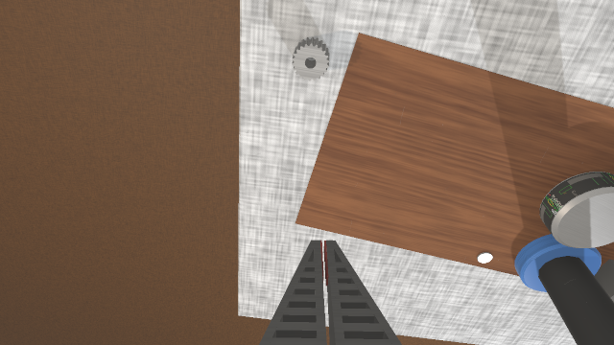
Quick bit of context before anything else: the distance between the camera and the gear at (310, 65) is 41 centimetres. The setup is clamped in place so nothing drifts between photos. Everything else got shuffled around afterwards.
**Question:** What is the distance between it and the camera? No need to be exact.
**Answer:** 41 centimetres.

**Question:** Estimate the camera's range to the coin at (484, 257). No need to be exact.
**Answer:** Approximately 59 centimetres.

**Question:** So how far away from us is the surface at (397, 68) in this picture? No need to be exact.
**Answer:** Approximately 42 centimetres.

